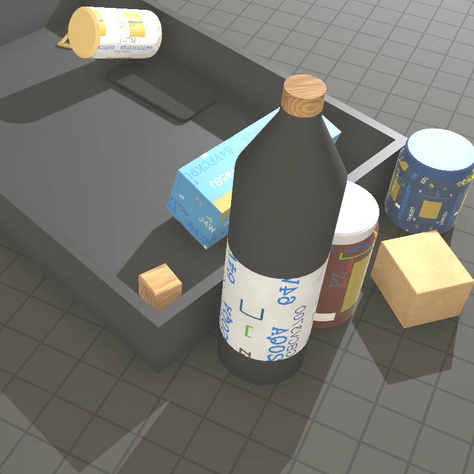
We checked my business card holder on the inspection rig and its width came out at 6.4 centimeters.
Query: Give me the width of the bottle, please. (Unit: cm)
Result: 8.4
